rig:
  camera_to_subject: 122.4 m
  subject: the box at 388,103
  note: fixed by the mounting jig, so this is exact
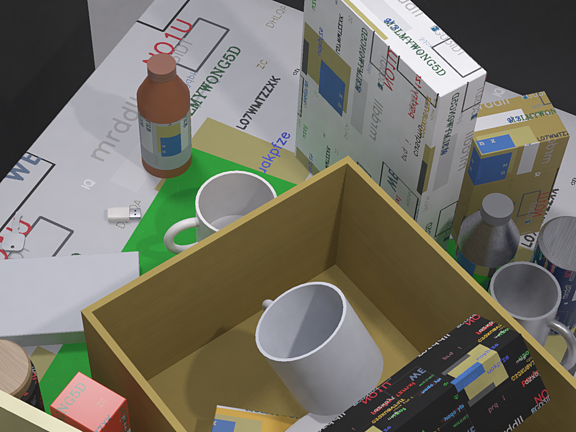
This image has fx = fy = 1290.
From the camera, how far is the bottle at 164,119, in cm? The depth is 135.5cm.
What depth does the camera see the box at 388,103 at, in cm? I think there's been a mix-up: it looks like 122.4cm, not 122.4 m.
